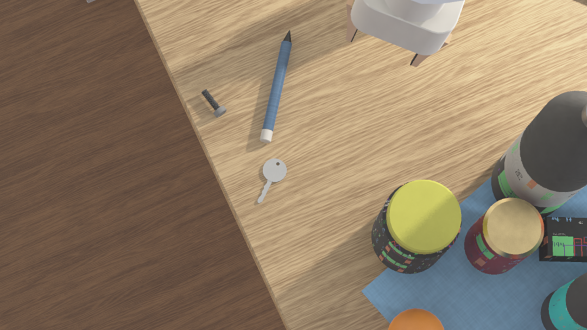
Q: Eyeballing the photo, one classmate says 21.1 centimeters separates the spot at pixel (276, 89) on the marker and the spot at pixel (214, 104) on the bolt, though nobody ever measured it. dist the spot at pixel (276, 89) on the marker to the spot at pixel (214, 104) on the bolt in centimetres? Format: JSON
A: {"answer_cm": 7.5}
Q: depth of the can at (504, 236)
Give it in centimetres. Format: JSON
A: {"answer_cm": 142.6}
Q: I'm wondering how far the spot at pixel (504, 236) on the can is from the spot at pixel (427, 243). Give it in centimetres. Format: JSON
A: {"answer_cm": 8.6}
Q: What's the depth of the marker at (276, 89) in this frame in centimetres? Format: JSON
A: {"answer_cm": 156.5}
